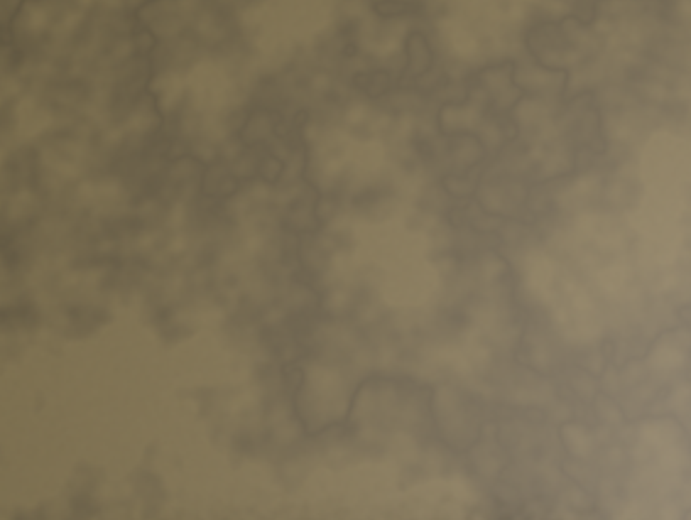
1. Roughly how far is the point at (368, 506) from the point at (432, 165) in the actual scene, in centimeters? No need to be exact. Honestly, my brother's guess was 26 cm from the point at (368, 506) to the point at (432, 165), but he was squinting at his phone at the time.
Roughly 3 cm
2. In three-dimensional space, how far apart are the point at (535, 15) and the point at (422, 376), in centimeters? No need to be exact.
Roughly 3 cm
